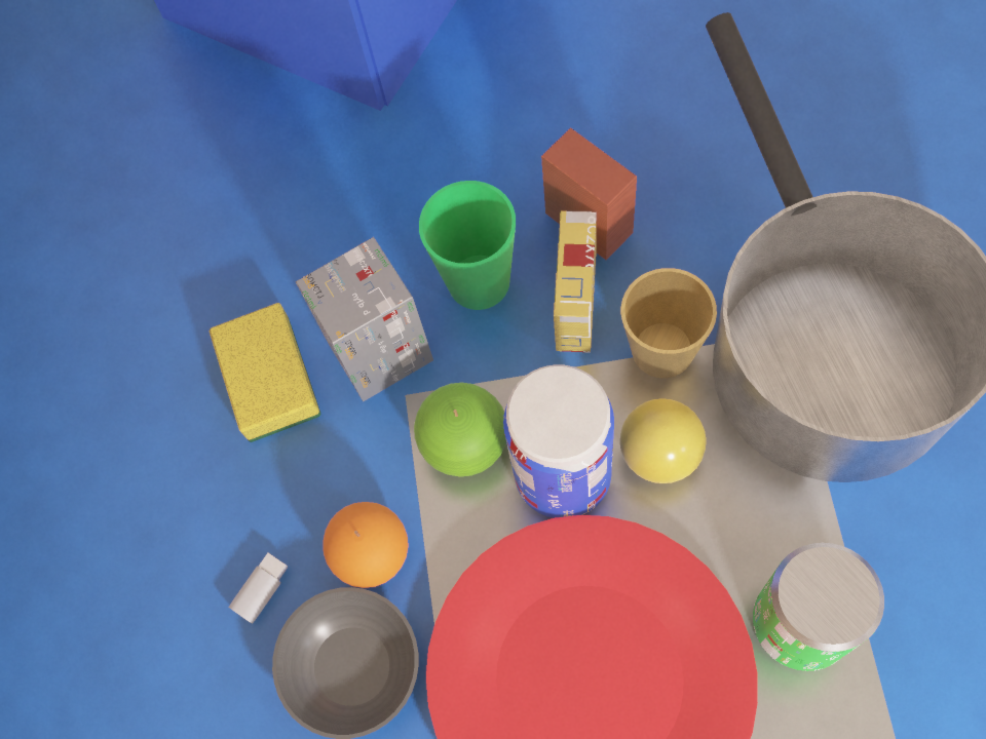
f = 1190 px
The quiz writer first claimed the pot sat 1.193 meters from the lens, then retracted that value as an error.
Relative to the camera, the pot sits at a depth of 0.984 meters.
